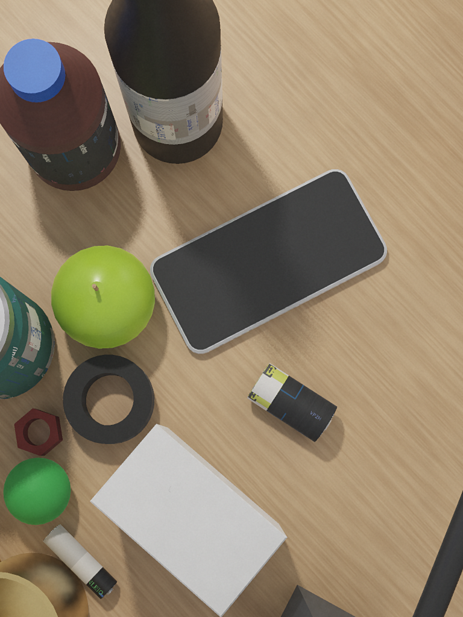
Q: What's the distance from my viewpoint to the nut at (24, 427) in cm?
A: The depth is 58 centimetres.
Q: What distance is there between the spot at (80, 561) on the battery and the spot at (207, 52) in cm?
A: Somewhere around 30.6 centimetres.
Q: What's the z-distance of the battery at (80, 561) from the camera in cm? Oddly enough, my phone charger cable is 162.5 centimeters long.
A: Roughly 56.6 centimetres from the viewpoint.
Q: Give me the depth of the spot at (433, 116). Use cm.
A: The spot at (433, 116) sits about 62.2 centimetres away.
